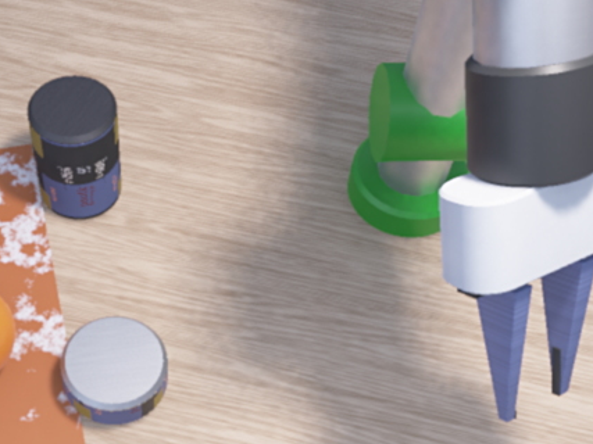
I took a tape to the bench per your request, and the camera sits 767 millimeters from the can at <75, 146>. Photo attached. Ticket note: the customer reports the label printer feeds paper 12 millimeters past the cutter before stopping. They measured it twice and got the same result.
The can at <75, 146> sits 767 millimeters from the camera.
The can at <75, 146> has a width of 66 millimeters.
